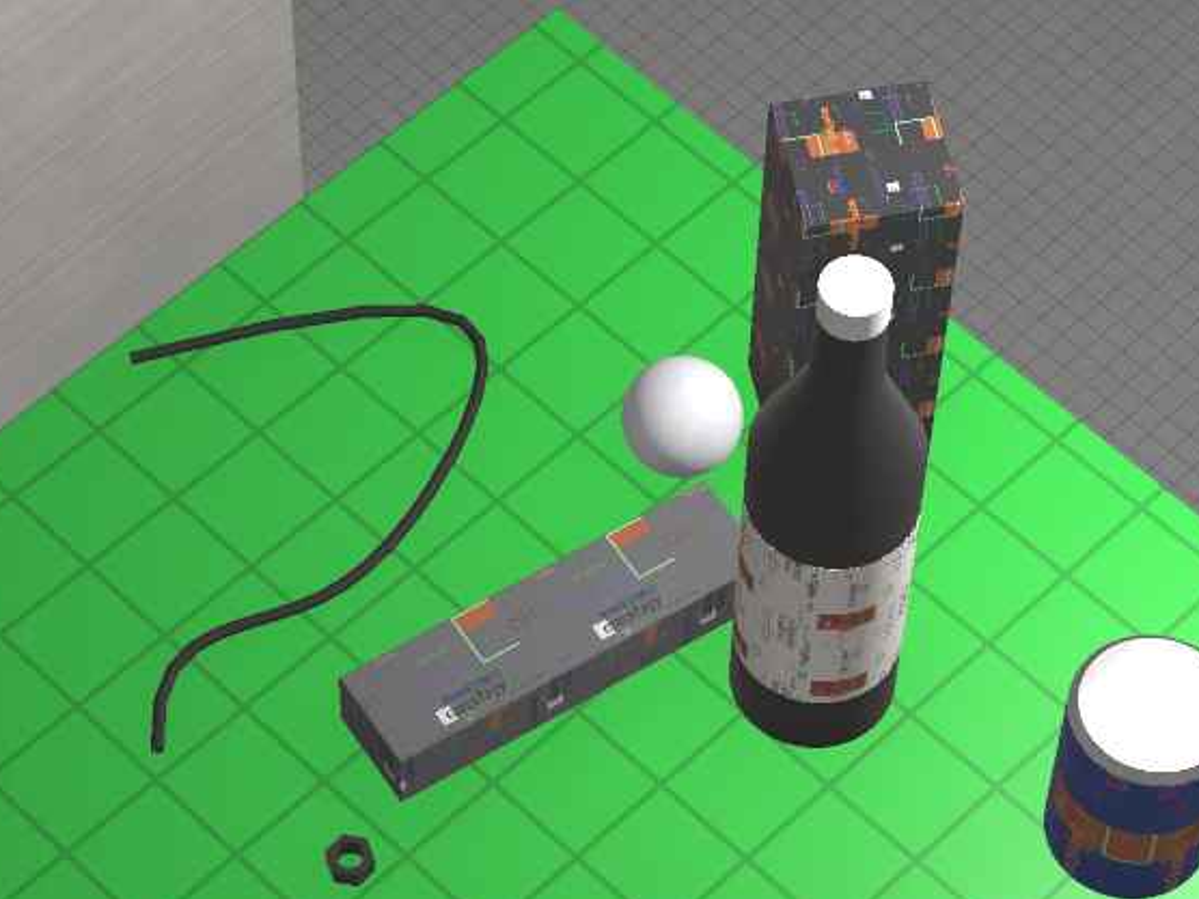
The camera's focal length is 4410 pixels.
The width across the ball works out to 6 cm.
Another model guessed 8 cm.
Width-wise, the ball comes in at 6 cm.
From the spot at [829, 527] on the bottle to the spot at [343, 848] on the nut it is 28 cm.
